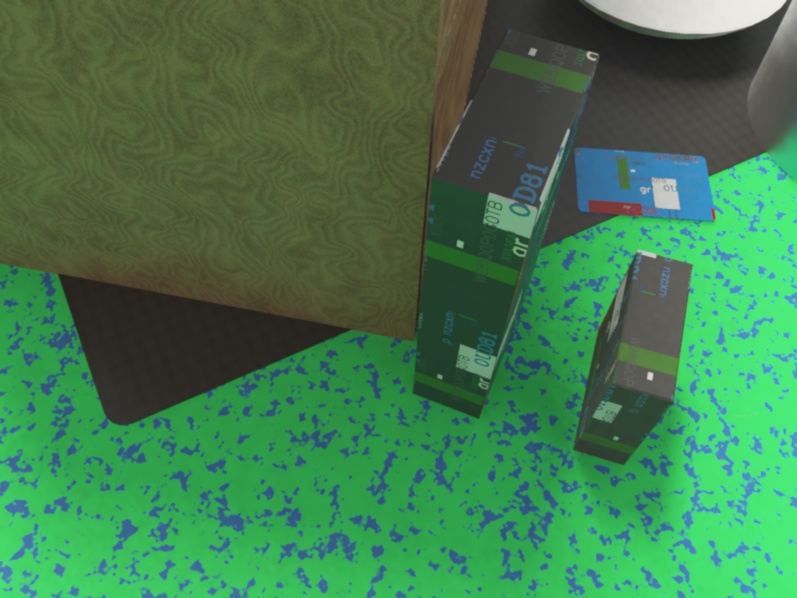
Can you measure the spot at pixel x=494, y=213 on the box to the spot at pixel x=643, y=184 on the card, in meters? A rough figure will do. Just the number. 0.26
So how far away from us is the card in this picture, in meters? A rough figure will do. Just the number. 0.49
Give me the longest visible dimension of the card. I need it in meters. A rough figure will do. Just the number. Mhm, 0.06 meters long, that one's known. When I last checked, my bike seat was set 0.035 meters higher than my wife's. 0.06
